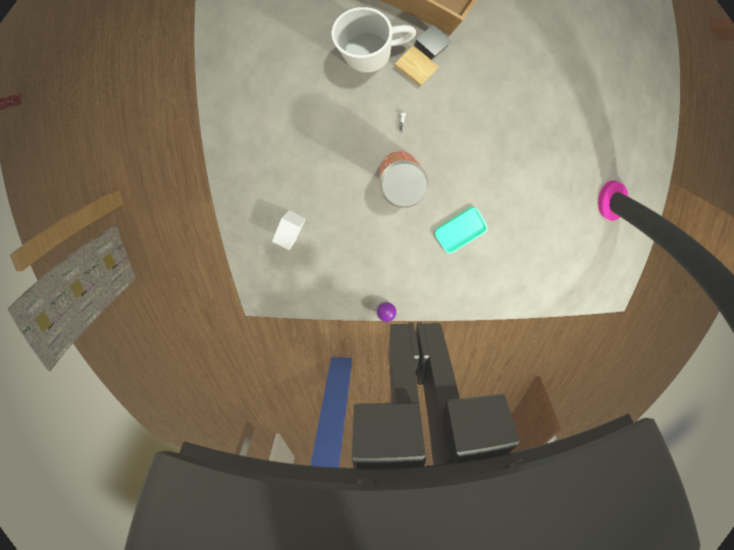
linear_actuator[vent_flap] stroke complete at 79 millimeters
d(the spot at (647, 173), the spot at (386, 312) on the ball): 717 millimeters
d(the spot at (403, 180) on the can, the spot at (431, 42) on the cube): 232 millimeters
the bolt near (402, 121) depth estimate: 399 millimeters
